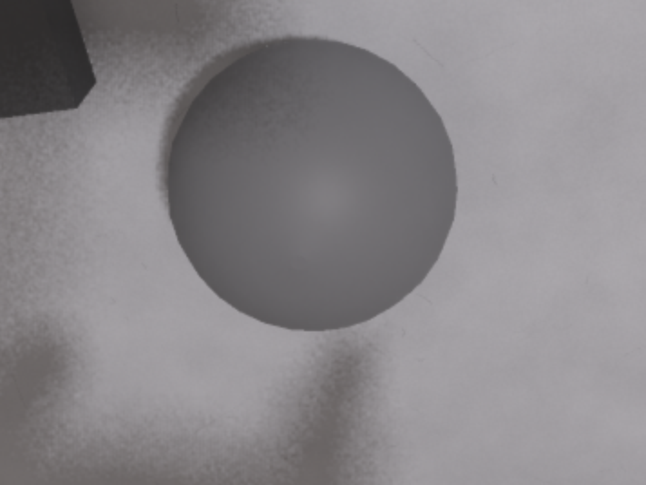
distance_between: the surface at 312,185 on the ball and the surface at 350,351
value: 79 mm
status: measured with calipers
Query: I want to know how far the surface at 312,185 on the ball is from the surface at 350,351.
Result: 79 mm
